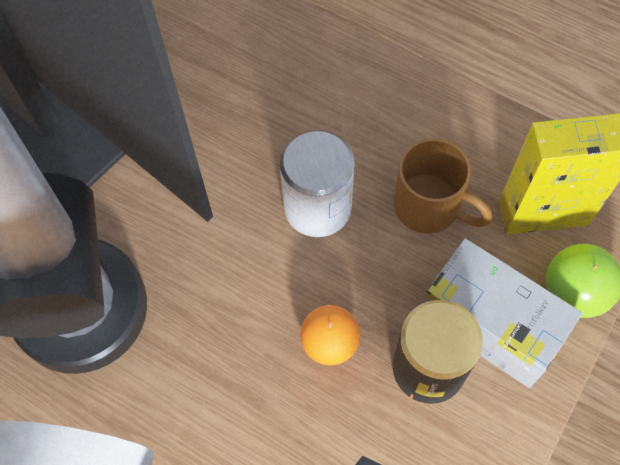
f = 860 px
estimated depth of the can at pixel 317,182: 83.7 cm
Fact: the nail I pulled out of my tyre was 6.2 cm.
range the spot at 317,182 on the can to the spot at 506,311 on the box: 21.9 cm
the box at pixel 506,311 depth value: 81.9 cm
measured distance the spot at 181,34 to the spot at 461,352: 52.9 cm
